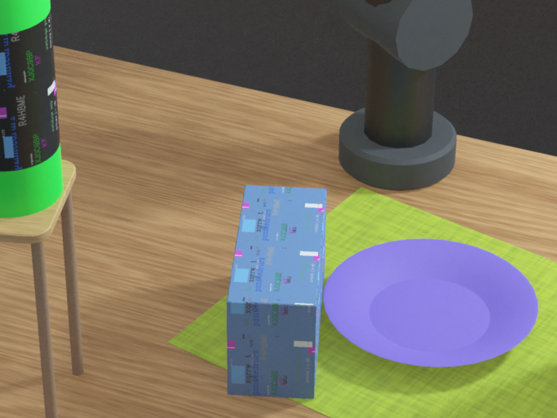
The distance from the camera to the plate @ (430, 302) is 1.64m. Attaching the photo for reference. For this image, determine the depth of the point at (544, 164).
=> 1.85m
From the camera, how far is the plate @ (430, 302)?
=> 1.64m
